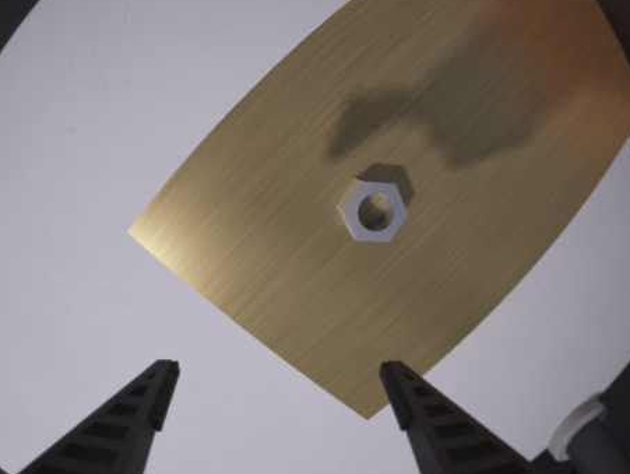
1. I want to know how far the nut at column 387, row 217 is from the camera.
Looks like 0.196 meters.
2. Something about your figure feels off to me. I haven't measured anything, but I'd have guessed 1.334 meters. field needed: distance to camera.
Around 0.196 meters.
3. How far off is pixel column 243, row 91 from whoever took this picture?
Somewhere near 0.175 meters.
